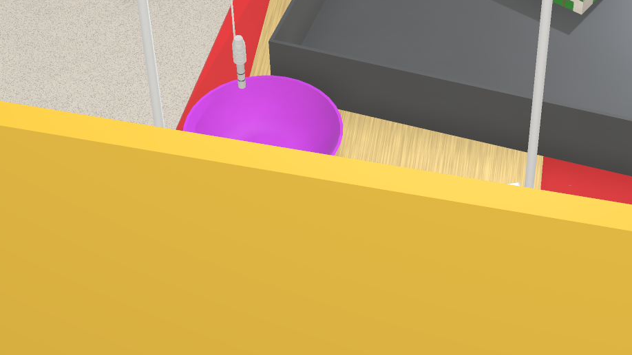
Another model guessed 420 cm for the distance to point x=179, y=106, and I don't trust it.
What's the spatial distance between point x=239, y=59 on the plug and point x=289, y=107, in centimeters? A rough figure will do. 36
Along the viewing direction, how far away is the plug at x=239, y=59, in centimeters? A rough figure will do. 134
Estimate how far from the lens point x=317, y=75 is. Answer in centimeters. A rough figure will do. 170
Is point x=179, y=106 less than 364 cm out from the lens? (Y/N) Y
